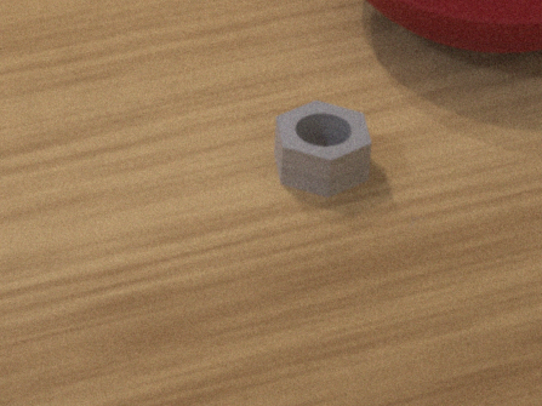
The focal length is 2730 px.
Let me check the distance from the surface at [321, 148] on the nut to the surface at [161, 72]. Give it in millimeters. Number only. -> 74
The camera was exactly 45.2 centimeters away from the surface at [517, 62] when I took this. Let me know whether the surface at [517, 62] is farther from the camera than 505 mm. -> no
